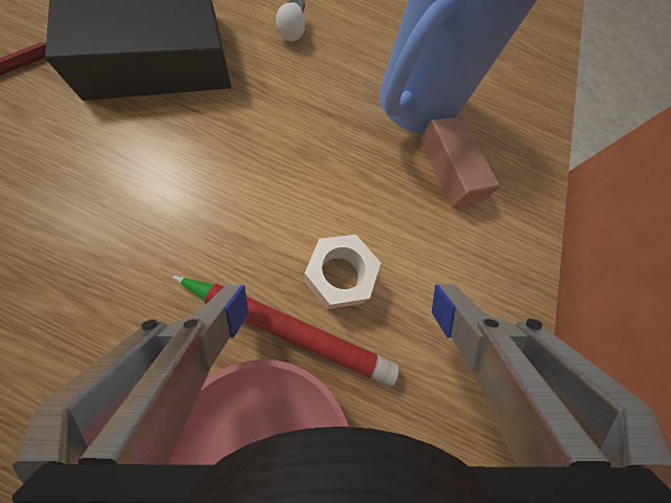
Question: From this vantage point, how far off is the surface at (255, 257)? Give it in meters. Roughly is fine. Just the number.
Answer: 0.16

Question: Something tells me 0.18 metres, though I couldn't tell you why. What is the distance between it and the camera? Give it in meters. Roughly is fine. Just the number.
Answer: 0.16

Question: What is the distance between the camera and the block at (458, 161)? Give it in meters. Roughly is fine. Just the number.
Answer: 0.18

